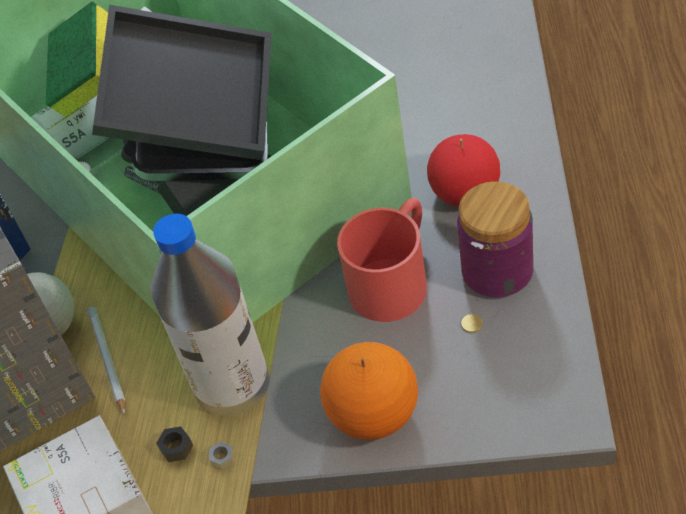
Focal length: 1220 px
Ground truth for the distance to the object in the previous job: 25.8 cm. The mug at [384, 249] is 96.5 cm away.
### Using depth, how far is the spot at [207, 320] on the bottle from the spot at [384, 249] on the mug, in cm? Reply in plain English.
20.1cm

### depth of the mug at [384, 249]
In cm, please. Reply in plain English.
Using the given value, 96.5cm.

